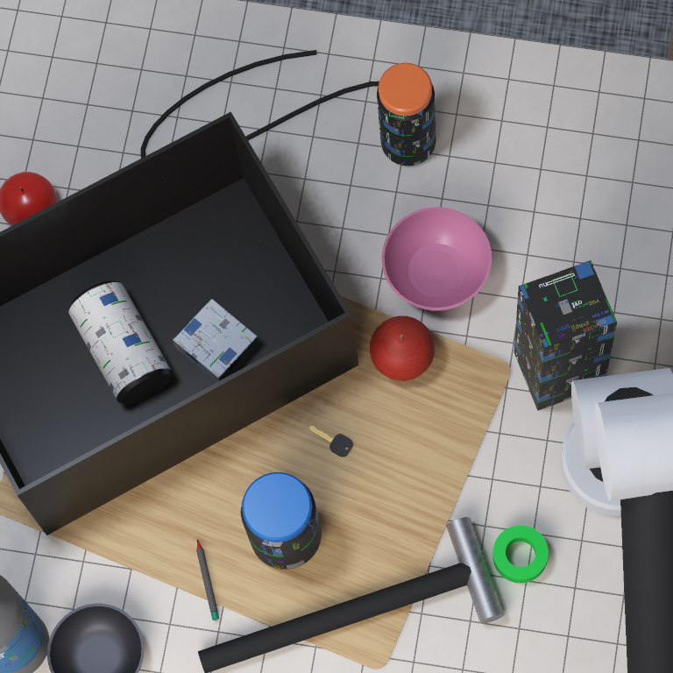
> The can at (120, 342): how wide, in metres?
Just about 0.07 m.
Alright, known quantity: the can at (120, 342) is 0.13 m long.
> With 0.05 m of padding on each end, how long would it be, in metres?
That comes to 0.23 m.
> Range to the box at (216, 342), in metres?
That's 2.4 m.
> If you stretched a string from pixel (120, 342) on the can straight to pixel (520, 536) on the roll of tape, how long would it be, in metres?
I get 0.46 m.
